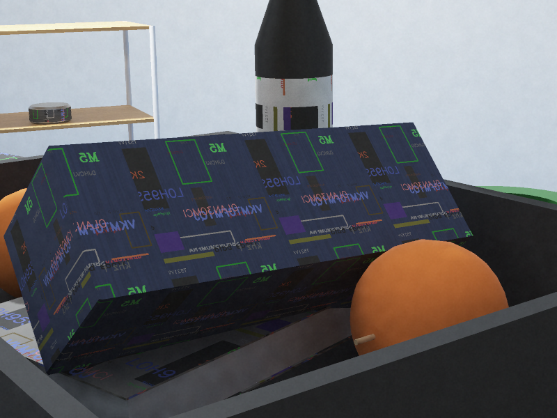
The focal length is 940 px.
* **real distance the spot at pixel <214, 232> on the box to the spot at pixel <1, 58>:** 423.8 cm
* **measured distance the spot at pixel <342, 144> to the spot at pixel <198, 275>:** 11.8 cm
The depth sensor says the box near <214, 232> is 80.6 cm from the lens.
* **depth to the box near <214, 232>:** 80.6 cm
